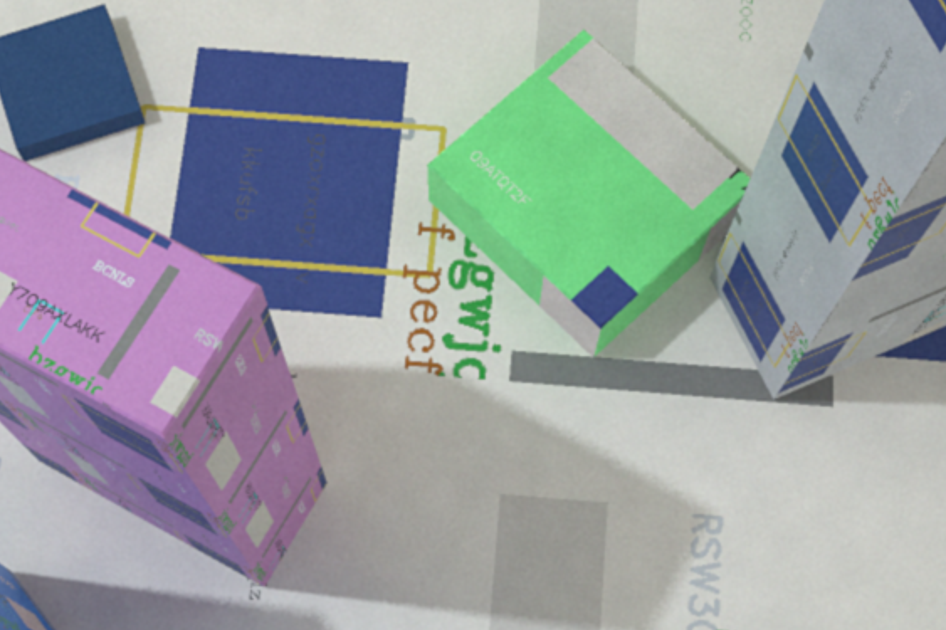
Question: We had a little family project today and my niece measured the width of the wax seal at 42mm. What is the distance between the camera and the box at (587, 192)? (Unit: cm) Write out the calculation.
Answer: Real size ≈ 8.8 cm
Opposite edges: (498, 103), (681, 277)
Apparent size = √((681 − 498)² + (277 − 103)²) = 253 px
Focal length ≈ 1410 px
Depth = focal length × real size / apparent size = 1410 × 8.8 / 253 = 49.0 cm
